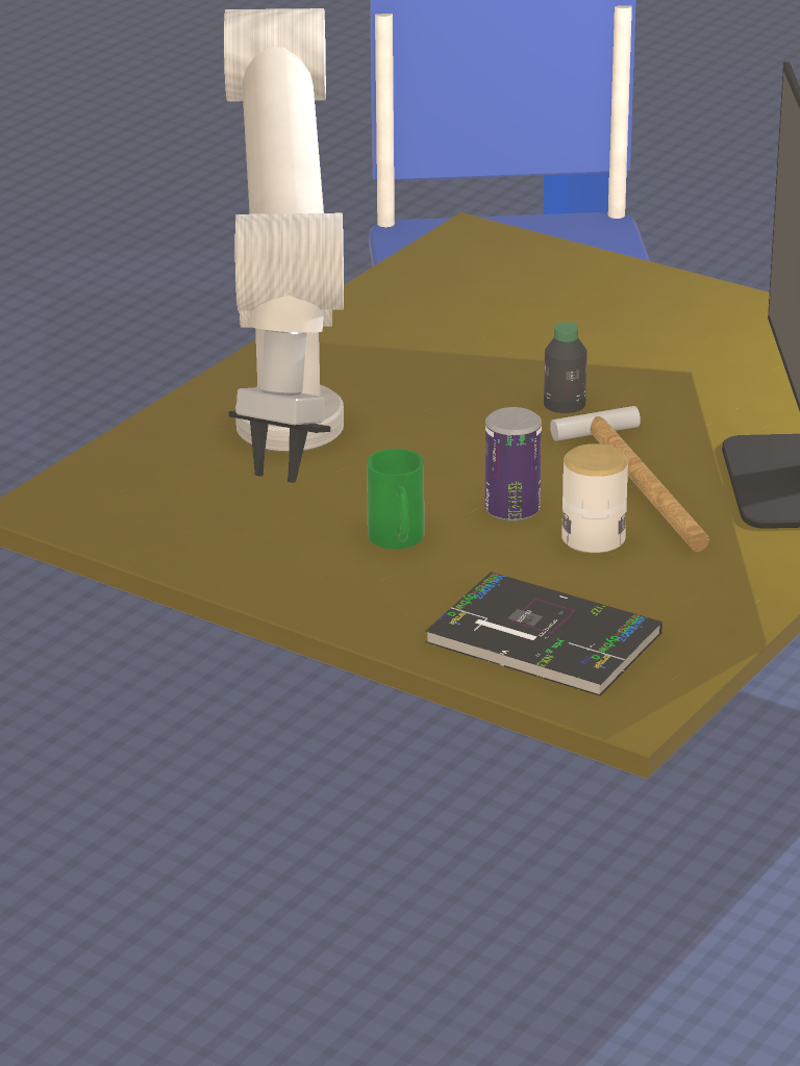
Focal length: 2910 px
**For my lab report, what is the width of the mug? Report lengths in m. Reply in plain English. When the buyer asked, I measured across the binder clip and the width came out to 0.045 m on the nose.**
Around 0.07 m, I'd say.

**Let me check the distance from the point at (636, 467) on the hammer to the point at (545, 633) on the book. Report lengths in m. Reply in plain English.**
0.38 m

